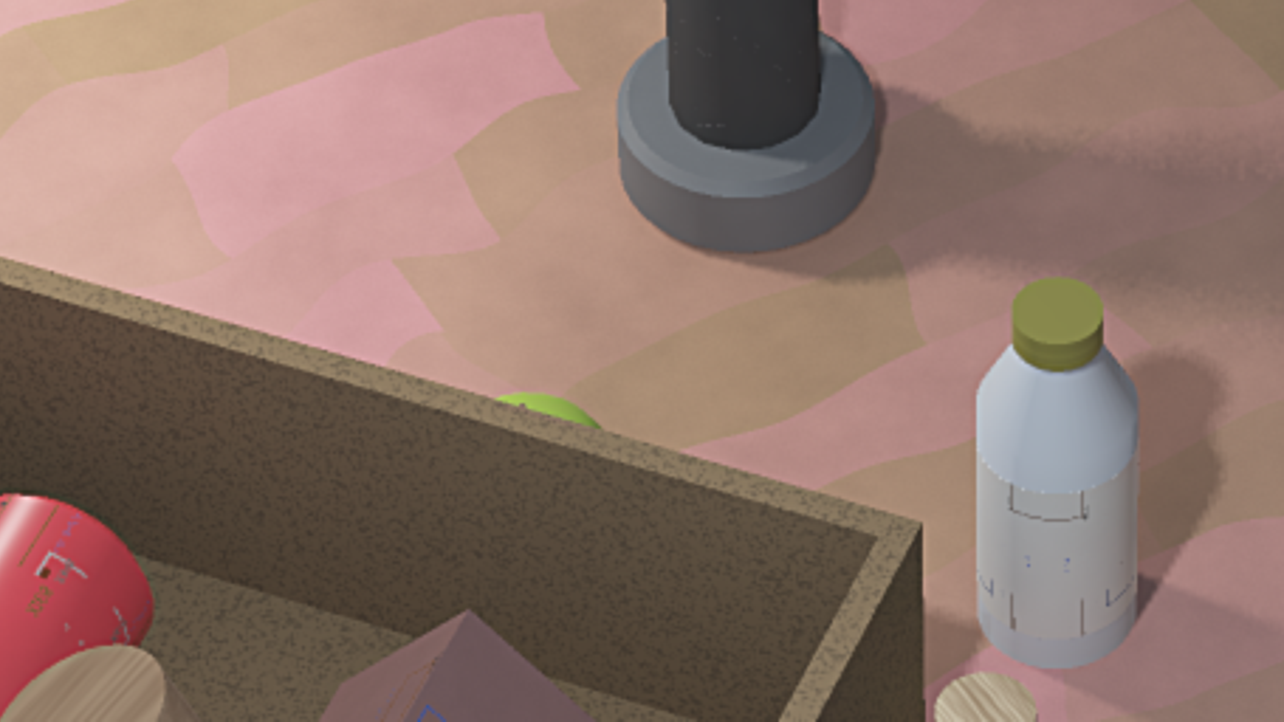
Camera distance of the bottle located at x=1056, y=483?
2.8 metres

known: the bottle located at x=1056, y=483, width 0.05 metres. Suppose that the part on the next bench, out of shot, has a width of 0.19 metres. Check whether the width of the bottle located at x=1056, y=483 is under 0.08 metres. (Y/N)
Y

